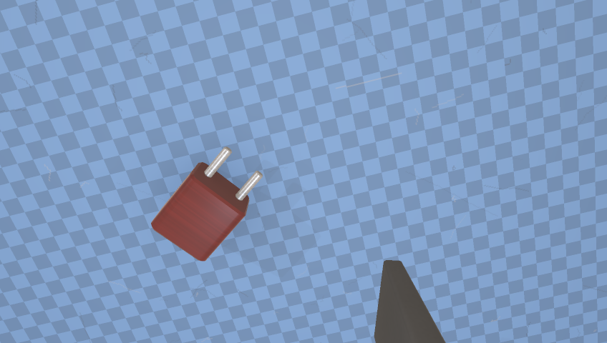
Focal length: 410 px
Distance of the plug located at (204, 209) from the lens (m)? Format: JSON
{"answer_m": 0.191}
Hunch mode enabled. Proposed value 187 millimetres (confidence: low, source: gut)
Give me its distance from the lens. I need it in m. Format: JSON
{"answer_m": 0.191}
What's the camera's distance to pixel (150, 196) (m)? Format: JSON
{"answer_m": 0.215}
